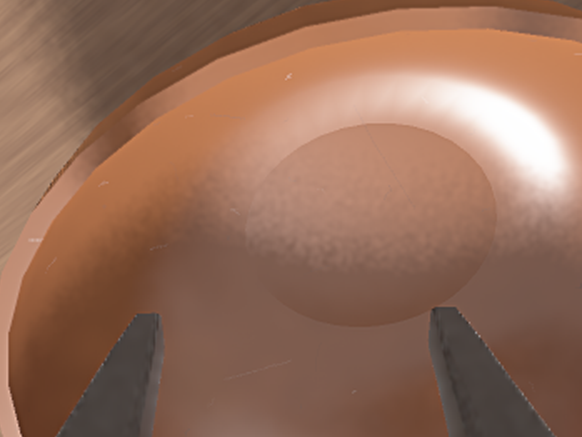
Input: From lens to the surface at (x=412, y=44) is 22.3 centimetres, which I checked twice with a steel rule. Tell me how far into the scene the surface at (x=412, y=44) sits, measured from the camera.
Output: 22.3 centimetres
